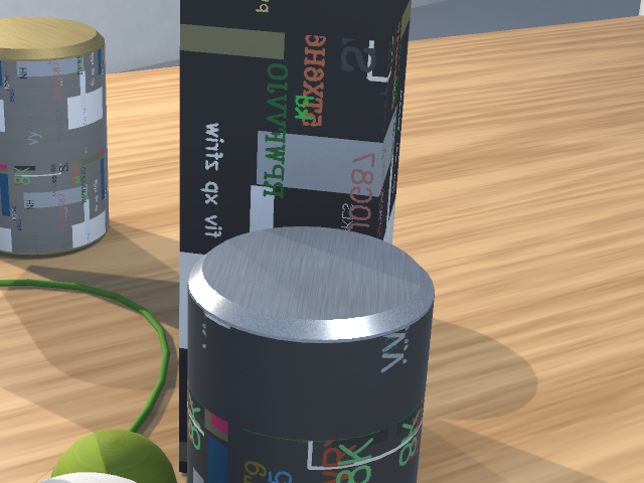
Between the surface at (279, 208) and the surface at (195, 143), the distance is 3.5 cm.
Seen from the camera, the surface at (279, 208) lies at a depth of 40 cm.
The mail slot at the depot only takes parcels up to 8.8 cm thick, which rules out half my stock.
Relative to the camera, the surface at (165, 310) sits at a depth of 57 cm.
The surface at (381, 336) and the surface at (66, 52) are 30.7 cm apart.
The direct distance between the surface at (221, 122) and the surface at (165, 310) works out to 19.7 cm.
